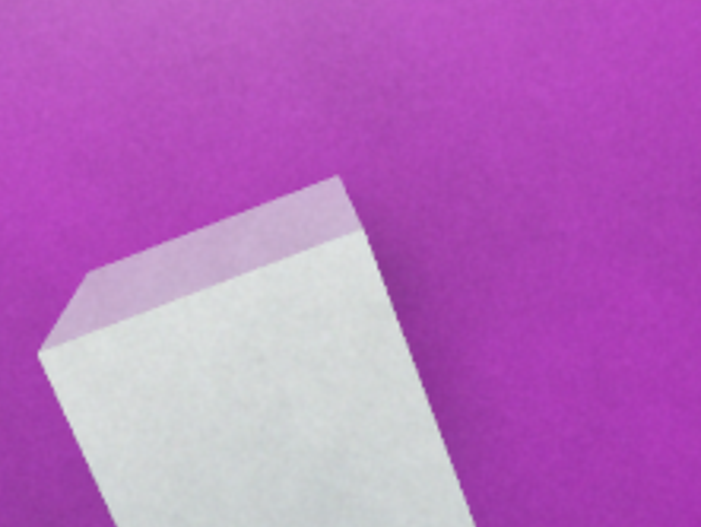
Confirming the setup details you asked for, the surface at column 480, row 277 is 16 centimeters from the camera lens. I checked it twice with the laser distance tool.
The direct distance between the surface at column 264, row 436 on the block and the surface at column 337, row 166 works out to 4.6 centimeters.
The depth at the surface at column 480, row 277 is 16 centimeters.
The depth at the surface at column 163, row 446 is 12.2 centimeters.
